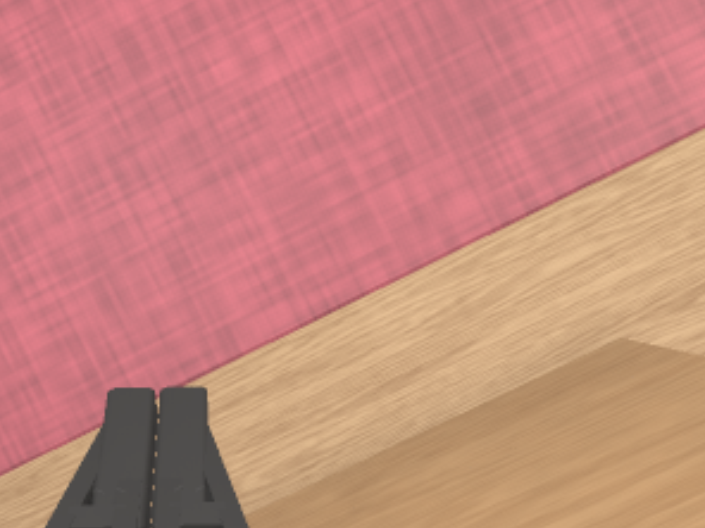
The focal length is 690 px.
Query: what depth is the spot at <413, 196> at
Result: Somewhere near 29.6 centimeters.
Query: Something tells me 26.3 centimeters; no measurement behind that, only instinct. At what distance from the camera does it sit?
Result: 29.6 centimeters from the camera.
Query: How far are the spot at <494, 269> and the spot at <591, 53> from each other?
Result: About 64 centimeters, straight-line.
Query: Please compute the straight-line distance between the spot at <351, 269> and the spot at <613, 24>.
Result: It's about 14.6 centimeters.
